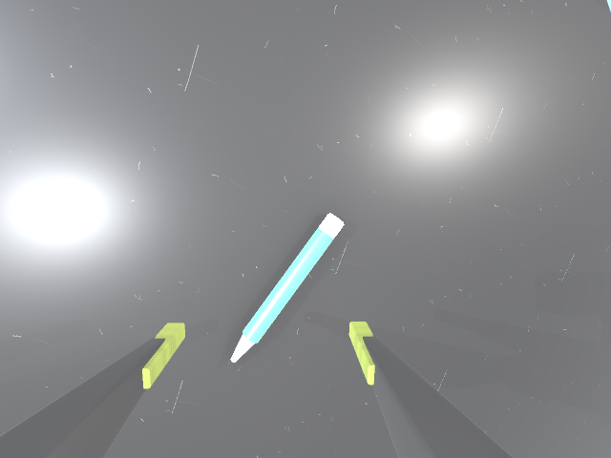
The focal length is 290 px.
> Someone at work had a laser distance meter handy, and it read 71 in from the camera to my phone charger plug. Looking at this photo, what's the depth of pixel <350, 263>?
That's 8.5 in.
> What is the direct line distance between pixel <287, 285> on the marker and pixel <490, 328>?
Looks like 7.6 in.
